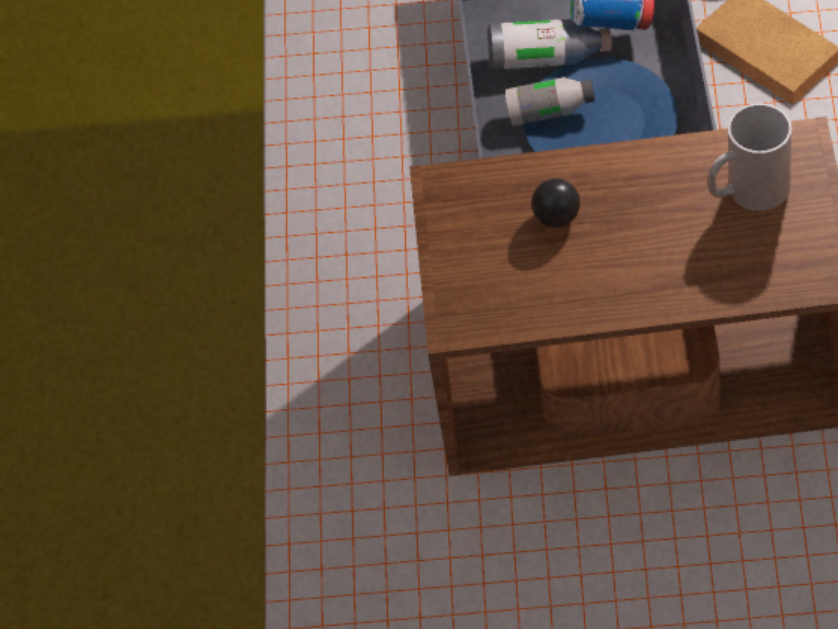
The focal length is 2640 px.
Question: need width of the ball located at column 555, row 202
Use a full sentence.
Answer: The width across the ball located at column 555, row 202 works out to 6 cm.

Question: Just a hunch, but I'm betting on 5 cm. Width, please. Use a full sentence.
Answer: The true width of the ball located at column 555, row 202 is 6 cm.

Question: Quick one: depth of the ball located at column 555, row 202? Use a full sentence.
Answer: In camera coordinates, the ball located at column 555, row 202 has a depth of 301 cm.

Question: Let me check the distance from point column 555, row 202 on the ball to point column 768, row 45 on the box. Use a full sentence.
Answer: The vector from point column 555, row 202 on the ball to point column 768, row 45 on the box has a length of 61 cm.

